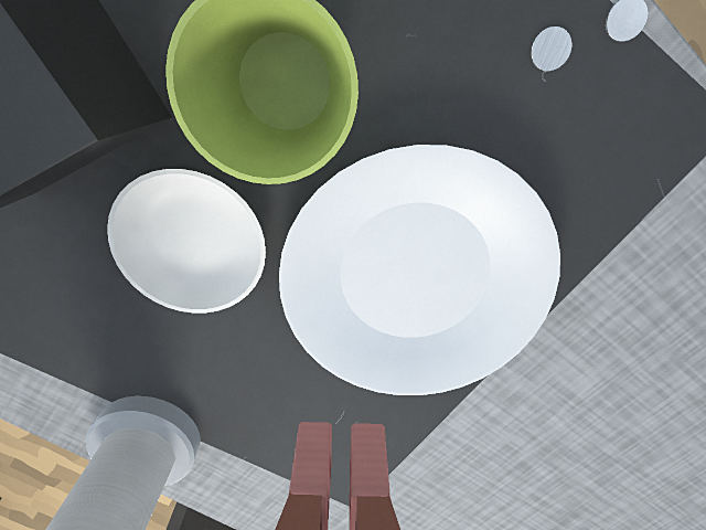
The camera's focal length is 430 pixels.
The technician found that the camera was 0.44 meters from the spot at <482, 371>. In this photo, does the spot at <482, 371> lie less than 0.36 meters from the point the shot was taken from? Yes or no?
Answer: no
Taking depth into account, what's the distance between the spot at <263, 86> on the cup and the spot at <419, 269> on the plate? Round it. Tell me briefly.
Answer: It comes to 0.21 meters.
